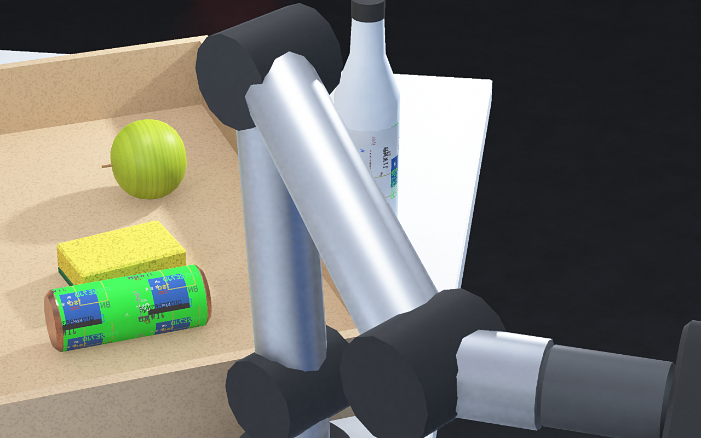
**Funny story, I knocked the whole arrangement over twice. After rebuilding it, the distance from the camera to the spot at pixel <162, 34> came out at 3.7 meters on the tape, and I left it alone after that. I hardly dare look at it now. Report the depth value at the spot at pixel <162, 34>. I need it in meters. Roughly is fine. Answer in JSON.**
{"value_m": 3.7}

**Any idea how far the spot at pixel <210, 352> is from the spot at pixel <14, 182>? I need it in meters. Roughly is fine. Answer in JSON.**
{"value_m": 0.3}

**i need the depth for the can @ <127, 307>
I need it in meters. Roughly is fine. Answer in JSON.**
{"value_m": 1.5}

